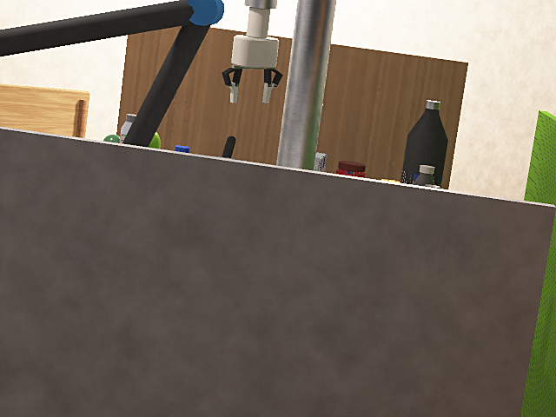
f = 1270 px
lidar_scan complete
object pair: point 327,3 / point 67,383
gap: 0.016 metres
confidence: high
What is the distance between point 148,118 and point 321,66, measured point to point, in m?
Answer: 0.34 metres
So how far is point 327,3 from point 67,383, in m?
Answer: It looks closer to 0.84 metres, so I'd double-check that 0.016 metres.
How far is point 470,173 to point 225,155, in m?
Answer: 3.47 metres
